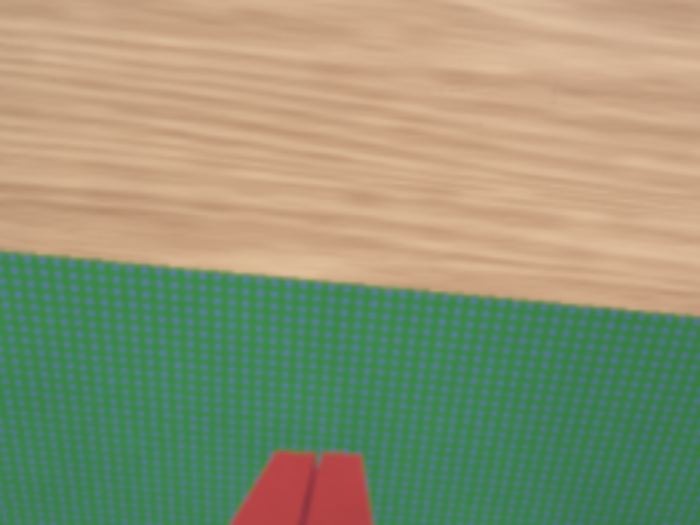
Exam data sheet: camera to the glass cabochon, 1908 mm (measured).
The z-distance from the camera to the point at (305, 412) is 1377 mm.
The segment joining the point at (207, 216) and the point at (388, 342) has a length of 972 mm.
